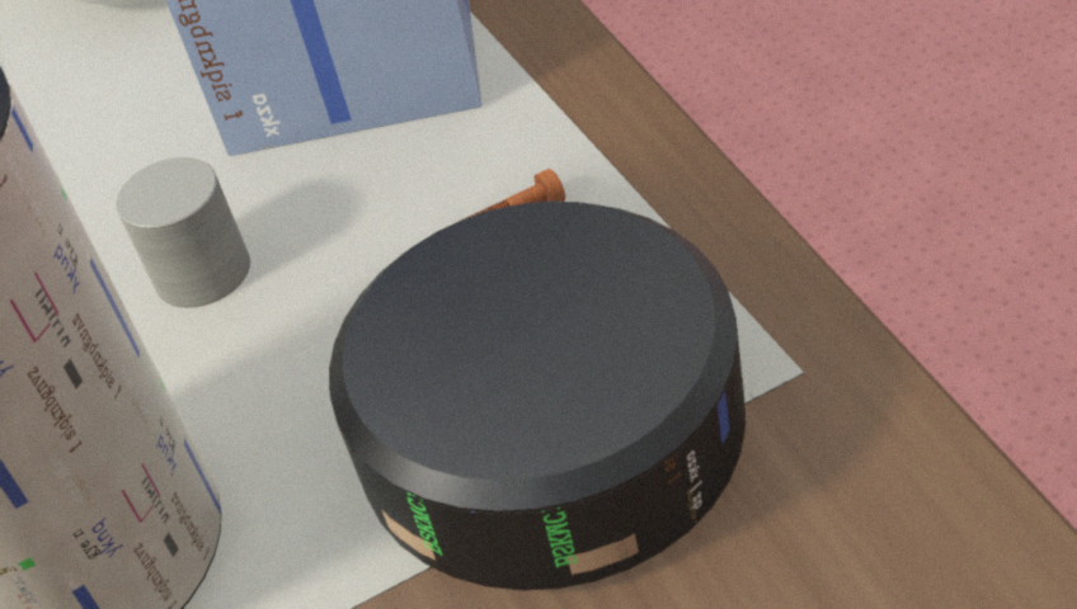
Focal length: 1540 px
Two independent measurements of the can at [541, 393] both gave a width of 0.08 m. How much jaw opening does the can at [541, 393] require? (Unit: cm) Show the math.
True size = 8.0 cm (from the question)
There's nothing to calculate: the width is 8.0 cm.
